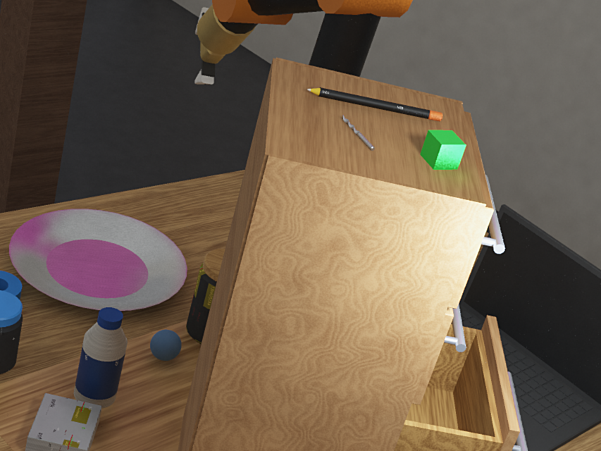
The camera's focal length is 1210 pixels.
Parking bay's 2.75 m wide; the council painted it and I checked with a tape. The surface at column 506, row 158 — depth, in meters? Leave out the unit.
4.25
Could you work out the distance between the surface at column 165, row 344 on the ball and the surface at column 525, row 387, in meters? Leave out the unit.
0.55
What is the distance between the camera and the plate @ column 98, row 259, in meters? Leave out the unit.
1.84
